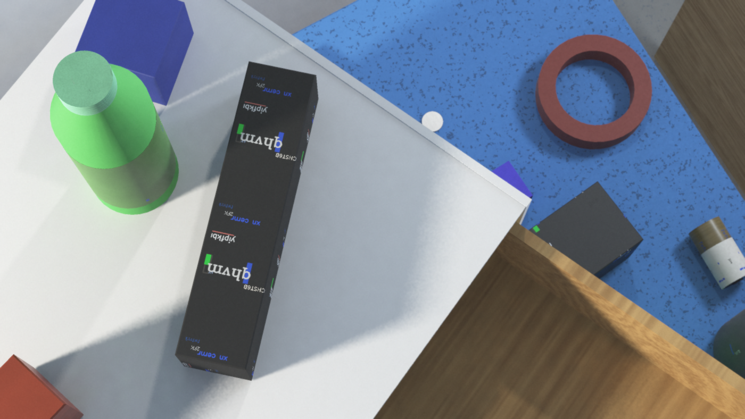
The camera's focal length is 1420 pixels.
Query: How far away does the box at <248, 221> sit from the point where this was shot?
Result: 81.5 cm
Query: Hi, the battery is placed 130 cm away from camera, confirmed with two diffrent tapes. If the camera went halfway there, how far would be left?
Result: 65 cm
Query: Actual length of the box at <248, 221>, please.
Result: 17.9 cm
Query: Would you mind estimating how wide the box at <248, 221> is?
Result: 4.7 cm
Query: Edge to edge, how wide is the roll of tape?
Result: 10.7 cm
